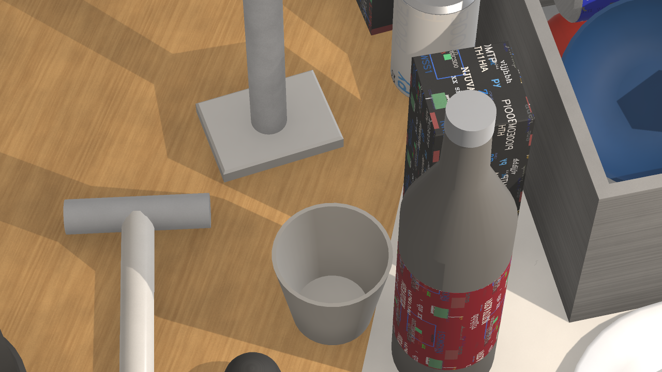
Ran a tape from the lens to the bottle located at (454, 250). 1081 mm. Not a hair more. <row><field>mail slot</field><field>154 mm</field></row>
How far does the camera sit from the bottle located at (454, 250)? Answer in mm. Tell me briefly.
I'll go with the given 1081 mm.

